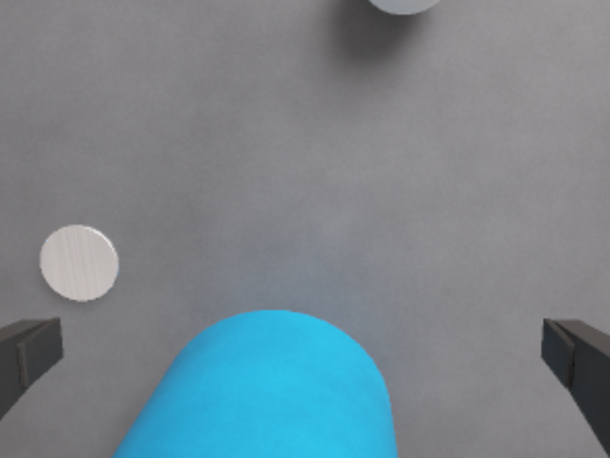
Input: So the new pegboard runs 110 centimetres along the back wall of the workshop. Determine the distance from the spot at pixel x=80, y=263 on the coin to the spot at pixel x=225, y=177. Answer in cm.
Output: Around 5.3 centimetres.
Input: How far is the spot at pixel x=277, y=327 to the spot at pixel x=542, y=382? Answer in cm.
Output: They're about 9 centimetres apart.
